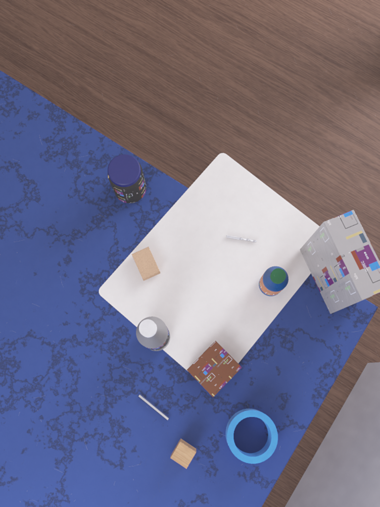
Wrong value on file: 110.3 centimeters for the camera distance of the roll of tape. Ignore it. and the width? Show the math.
Distance ≈ 103.4 cm
Opposite edges: (227, 424), (275, 448)
Apparent span = √((275 − 227)² + (448 − 424)²) = 54 px
Focal length ≈ 520 px
Physical span = distance × apparent span ÷ focal length = 103.4 × 54 ÷ 520 = 10.7 cm
